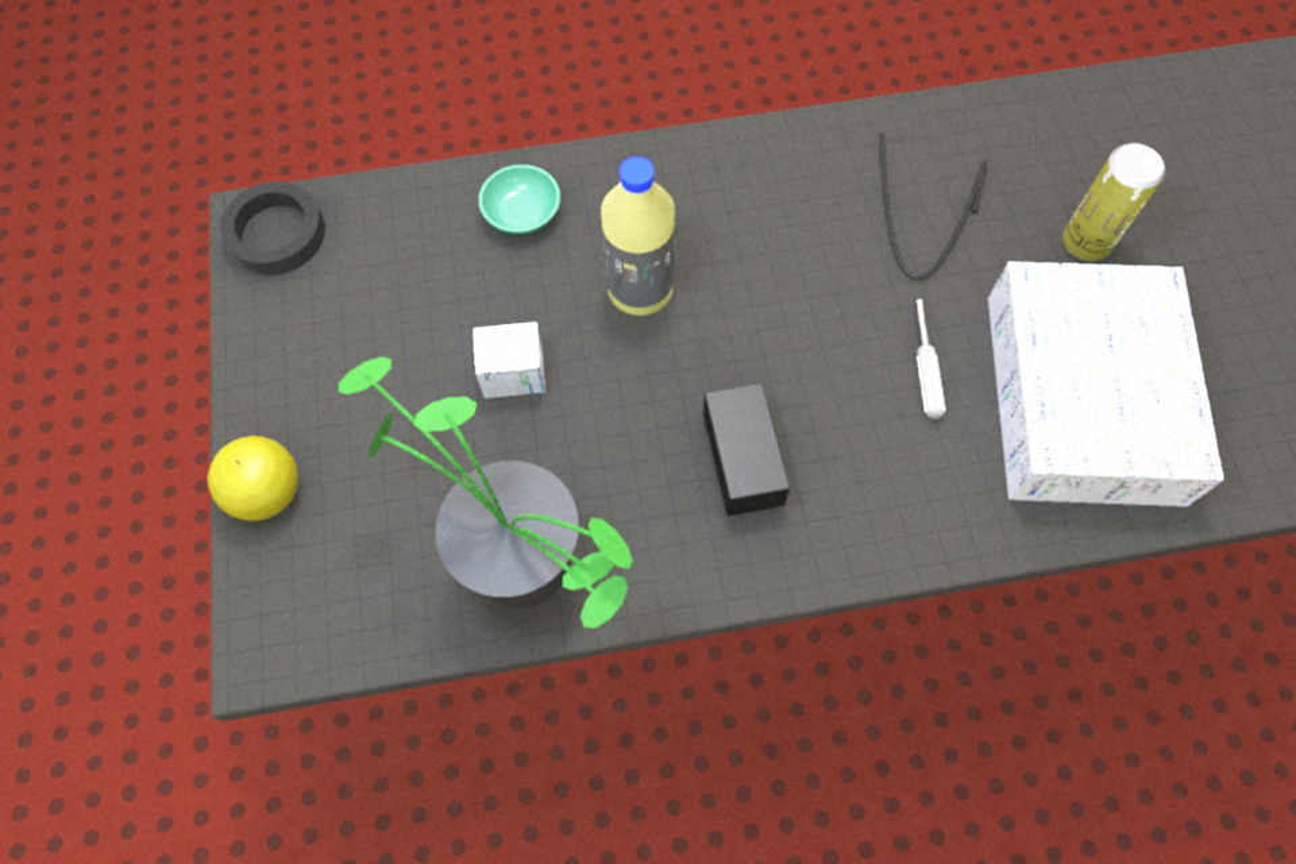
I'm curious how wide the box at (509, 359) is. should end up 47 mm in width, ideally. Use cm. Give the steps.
Depth ≈ 100.0 cm
Edge pixels: (476, 363), (542, 357)
Apparent size = √((542 - 476)² + (363 - 357)²) = 66 px
Focal length ≈ 1030 px
True size = depth × apparent size / focal length = 100.0 × 66 / 1030 = 6.4 cm
